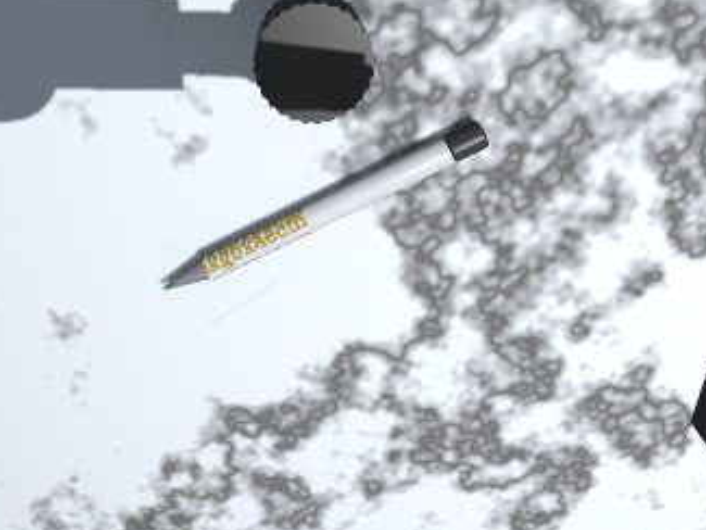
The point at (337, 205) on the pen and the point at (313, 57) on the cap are 2.3 inches apart.
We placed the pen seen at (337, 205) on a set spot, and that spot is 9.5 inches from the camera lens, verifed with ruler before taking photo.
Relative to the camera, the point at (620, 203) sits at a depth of 10.2 inches.
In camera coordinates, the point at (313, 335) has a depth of 10.9 inches.
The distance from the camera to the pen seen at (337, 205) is 9.5 inches.
